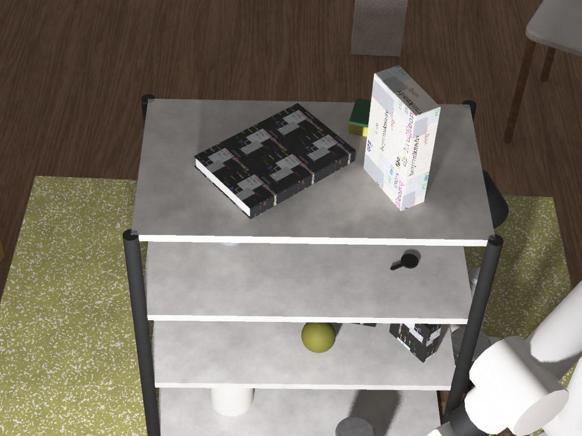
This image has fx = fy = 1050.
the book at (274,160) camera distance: 1.5 meters
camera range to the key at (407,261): 1.63 meters
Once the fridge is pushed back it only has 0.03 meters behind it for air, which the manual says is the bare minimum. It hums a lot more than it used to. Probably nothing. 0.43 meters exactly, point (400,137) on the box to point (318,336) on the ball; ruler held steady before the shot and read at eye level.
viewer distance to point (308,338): 1.69 meters
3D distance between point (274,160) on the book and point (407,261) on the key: 0.29 meters
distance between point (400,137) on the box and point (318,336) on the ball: 0.43 meters
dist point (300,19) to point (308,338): 2.49 meters
